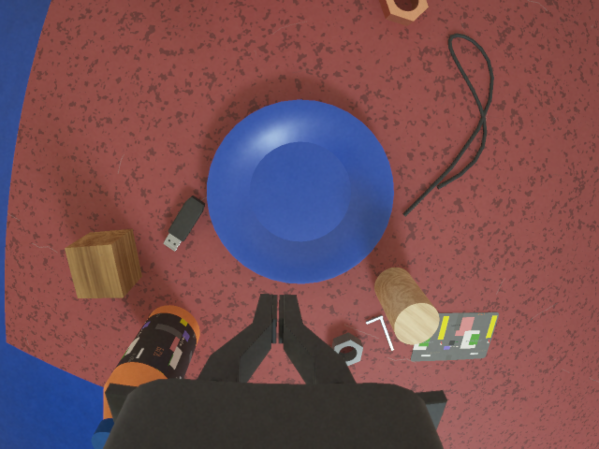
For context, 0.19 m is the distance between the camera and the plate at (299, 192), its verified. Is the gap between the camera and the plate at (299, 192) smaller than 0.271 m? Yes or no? Yes.
